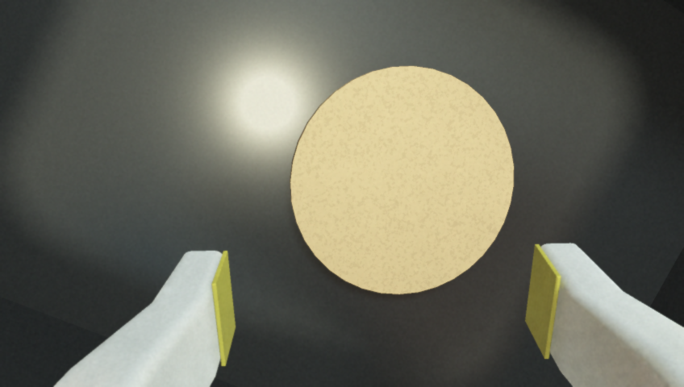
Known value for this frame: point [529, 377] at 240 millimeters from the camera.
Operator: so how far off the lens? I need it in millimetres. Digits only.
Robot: 240
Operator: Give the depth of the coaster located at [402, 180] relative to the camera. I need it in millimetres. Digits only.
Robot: 212
